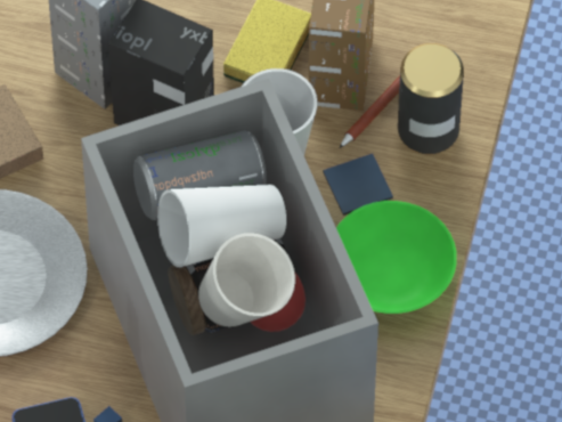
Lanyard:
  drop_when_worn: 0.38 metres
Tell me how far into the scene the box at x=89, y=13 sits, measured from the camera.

Approximately 4.25 metres.

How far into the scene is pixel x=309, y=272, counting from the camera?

Approximately 4.21 metres.

